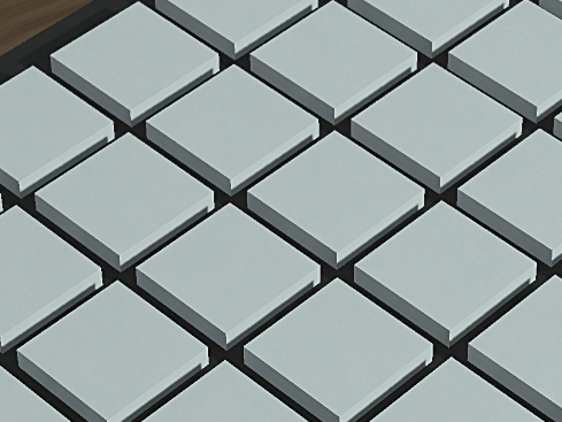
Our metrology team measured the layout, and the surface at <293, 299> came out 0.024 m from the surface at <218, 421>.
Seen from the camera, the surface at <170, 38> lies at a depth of 0.346 m.
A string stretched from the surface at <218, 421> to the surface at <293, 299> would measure 0.024 m.
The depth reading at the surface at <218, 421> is 0.295 m.
